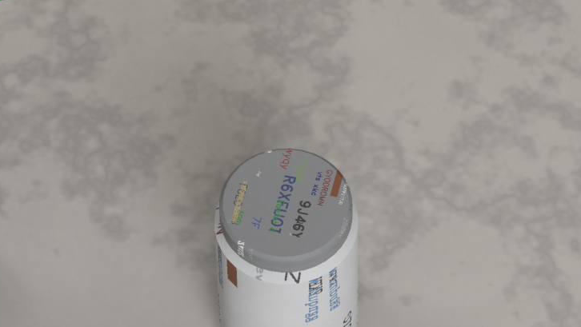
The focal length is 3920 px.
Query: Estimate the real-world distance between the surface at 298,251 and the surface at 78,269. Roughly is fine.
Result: Close to 0.2 m.
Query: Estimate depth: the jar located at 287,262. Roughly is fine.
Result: The camera is 2.1 m from the jar located at 287,262.
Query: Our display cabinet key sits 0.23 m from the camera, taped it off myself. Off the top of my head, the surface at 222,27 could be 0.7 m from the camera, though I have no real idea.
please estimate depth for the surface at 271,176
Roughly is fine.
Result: 2.1 m or so.
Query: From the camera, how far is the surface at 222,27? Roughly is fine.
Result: Looks like 2.3 m.
